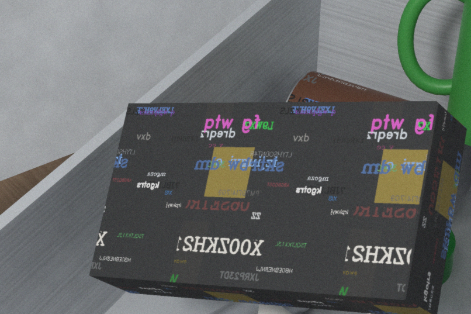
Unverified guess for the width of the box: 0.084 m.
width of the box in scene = 0.097 m
